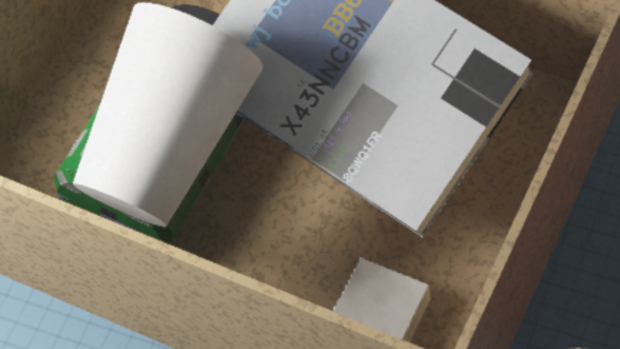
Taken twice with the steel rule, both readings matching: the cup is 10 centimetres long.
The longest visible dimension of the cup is 10 centimetres.
